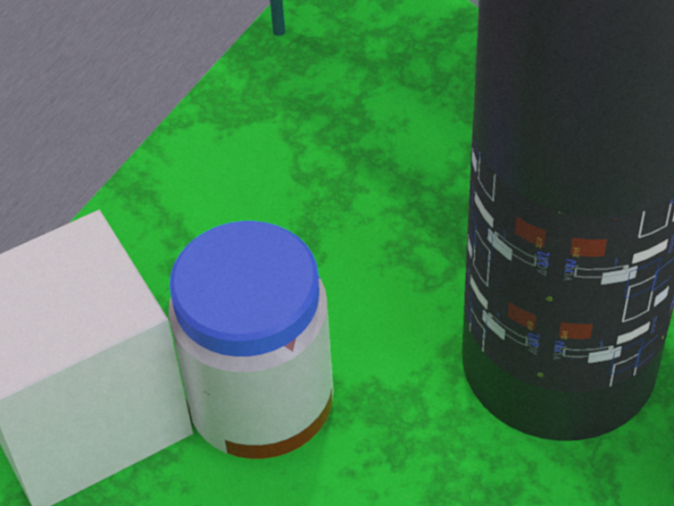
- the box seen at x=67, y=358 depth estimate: 59.1 centimetres
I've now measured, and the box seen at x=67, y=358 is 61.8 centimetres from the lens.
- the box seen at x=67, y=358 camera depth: 61.8 centimetres
